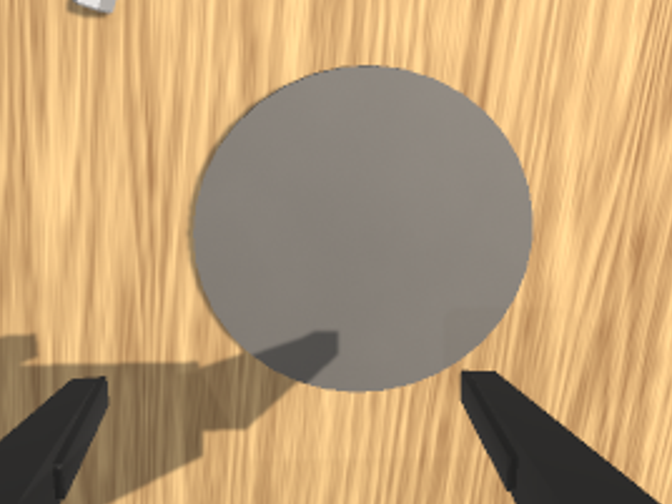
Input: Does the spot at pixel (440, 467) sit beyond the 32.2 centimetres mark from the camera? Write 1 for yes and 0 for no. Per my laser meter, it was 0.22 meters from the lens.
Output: 0
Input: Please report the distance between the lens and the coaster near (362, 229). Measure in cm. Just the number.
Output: 19.1
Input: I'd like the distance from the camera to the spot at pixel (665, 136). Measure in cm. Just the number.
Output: 19.4
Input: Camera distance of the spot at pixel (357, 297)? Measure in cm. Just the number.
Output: 19.7
